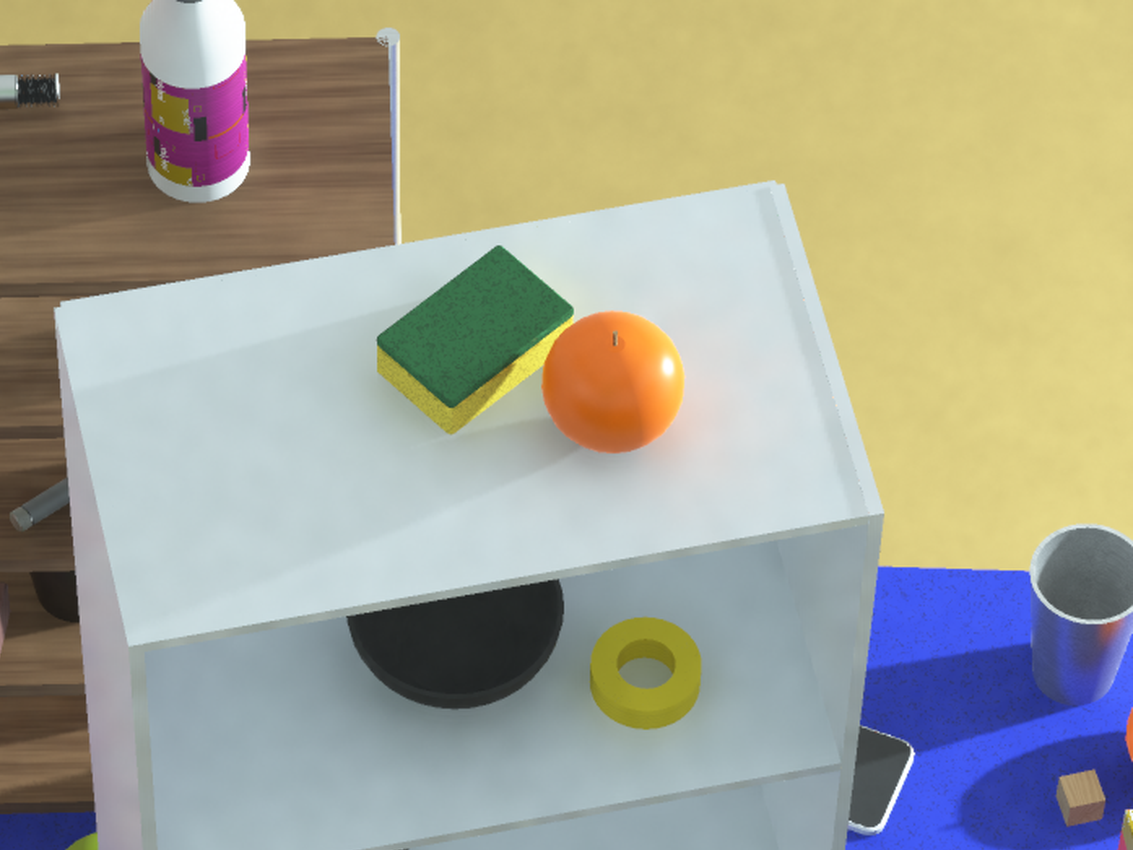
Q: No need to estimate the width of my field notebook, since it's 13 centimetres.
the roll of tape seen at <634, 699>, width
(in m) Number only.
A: 0.06
